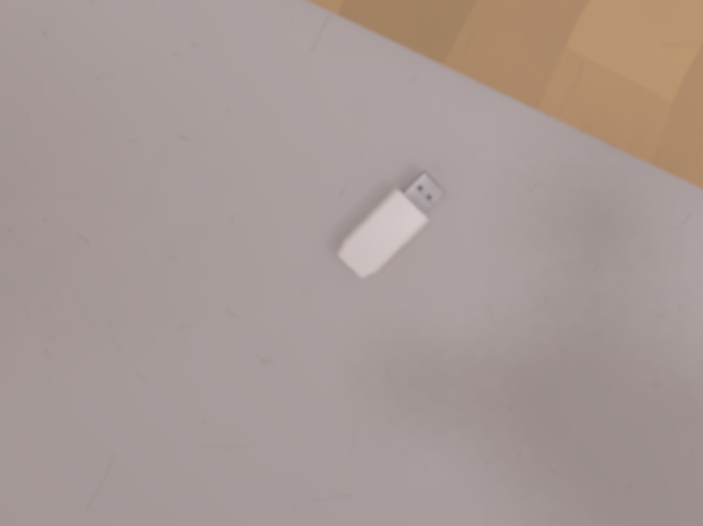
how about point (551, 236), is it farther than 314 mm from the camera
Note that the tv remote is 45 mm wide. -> Yes.
